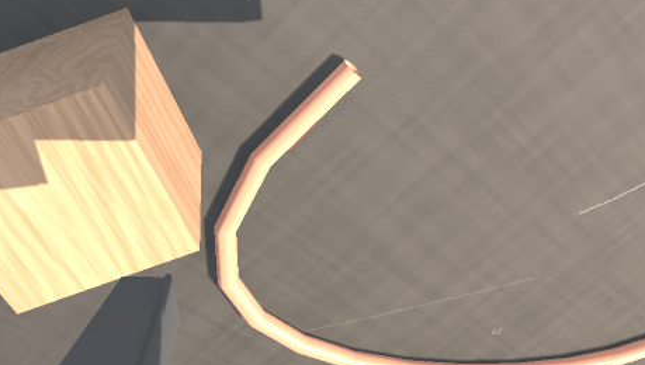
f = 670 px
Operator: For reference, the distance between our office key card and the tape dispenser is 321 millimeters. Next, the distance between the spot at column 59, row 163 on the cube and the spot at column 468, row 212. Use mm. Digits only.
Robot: 107
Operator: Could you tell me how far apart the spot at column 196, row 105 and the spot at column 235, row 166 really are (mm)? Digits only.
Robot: 18
